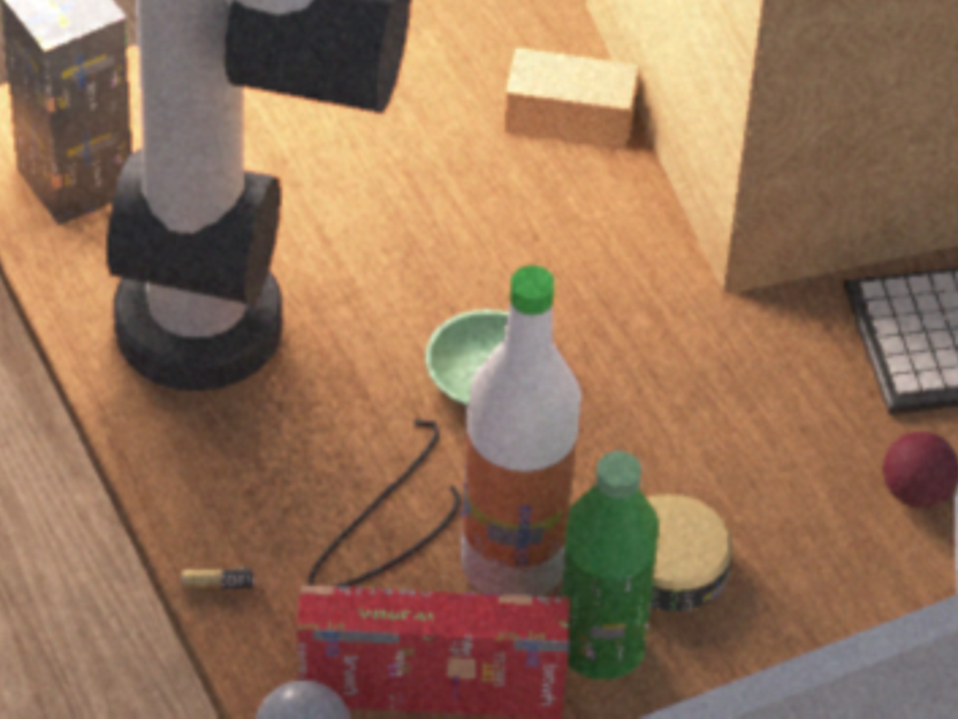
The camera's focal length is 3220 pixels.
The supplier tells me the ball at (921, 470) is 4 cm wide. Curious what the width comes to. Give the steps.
Actual size ≈ 4.0 cm (given)
No estimate is needed, so the answer is 4.0 cm.
